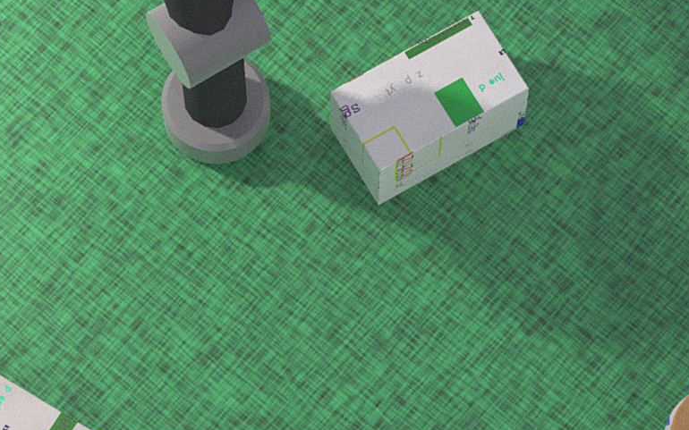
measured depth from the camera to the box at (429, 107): 2.4 metres
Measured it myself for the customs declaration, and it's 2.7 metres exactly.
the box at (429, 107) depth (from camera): 2.7 metres
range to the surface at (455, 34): 2.7 metres
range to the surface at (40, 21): 2.8 metres
